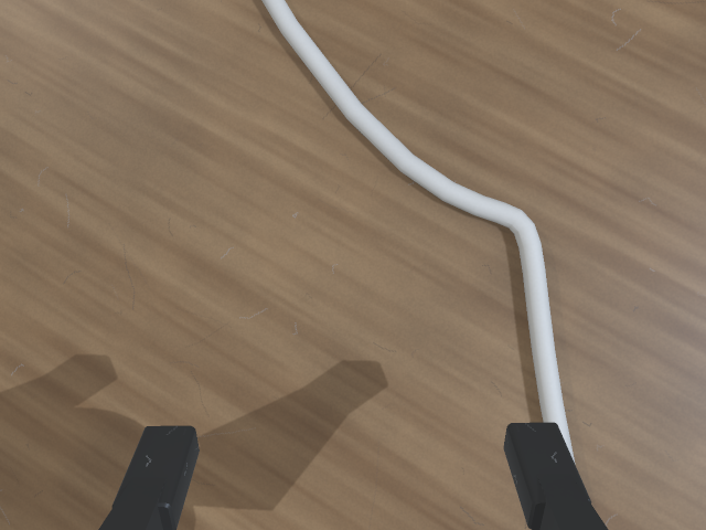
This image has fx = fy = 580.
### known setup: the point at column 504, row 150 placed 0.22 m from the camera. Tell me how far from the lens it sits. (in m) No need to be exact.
0.22

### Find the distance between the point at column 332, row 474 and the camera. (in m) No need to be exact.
0.22

